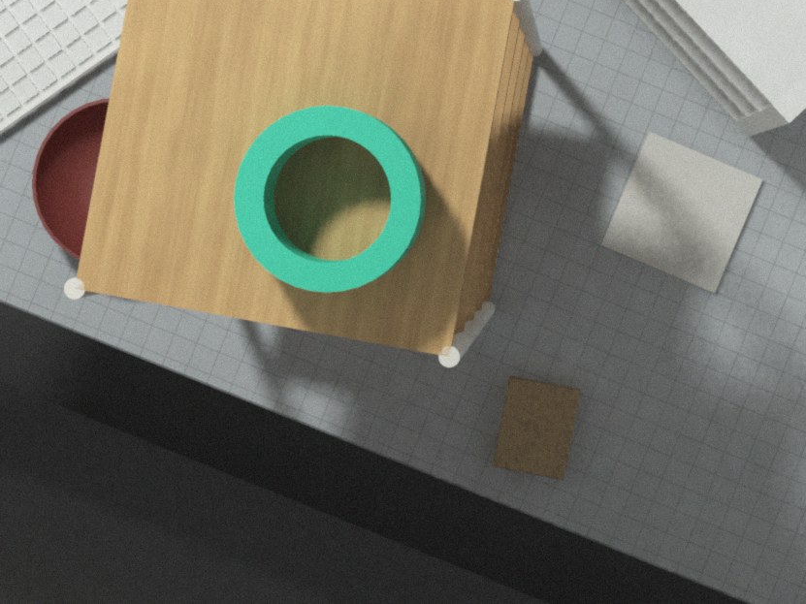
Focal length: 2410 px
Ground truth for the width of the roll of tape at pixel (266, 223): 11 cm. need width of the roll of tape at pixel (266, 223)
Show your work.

True size ≈ 11.0 cm (as stated)
No estimate is needed, so the answer is 11.0 cm.
